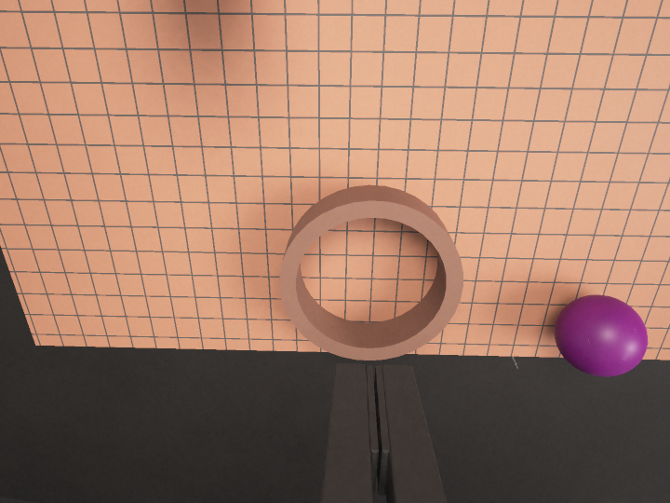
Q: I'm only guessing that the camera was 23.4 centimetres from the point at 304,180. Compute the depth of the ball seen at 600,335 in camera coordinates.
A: 21.7 centimetres
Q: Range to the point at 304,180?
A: 22.5 centimetres
